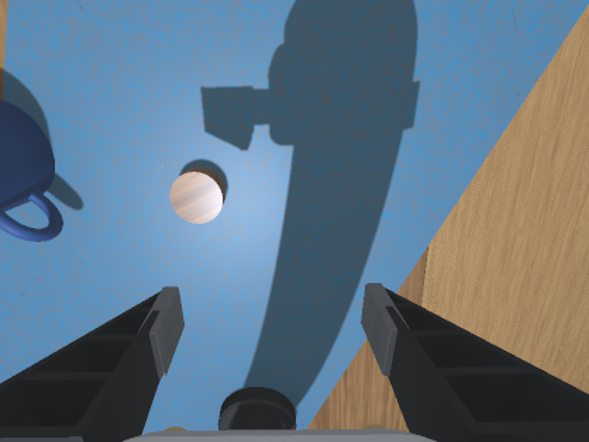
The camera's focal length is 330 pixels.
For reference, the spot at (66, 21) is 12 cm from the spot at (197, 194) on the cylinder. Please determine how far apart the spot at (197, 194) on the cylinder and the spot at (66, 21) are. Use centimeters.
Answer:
12 cm
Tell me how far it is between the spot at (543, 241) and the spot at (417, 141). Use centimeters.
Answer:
85.1 cm
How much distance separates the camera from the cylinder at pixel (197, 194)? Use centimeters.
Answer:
20.9 cm
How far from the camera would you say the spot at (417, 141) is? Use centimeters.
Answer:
22.8 cm
